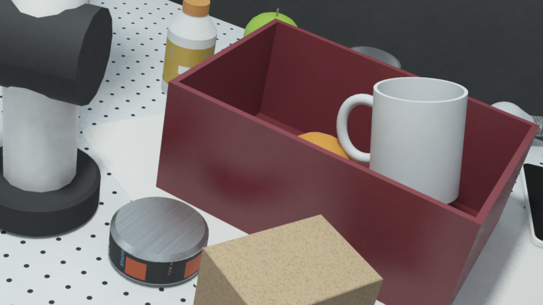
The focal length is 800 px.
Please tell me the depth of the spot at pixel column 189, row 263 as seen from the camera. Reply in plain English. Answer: Roughly 26.7 in from the viewpoint.
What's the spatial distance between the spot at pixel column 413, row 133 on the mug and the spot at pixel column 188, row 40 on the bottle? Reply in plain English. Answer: ~12.5 in
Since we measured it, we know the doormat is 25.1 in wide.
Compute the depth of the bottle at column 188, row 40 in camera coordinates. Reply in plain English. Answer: The camera is 35 in from the bottle at column 188, row 40.
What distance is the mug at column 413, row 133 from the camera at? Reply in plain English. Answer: 26.9 in or so.
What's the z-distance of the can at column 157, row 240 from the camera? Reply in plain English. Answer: That's 26.6 in.
